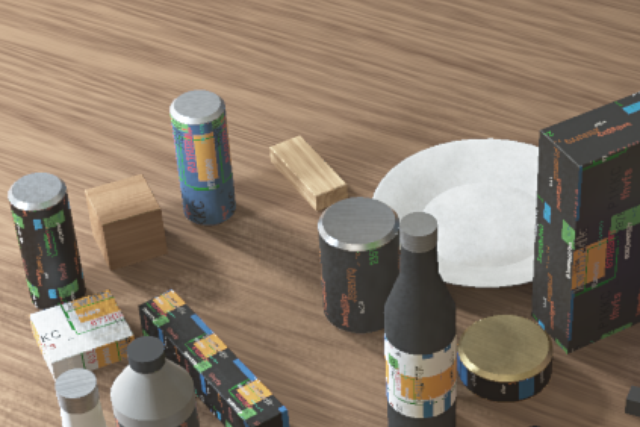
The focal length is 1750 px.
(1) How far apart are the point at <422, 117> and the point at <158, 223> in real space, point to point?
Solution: 0.34 m
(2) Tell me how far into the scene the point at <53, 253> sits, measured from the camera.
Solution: 1.61 m
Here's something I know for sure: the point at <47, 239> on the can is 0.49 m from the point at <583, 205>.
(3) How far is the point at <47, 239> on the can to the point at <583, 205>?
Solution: 0.49 m
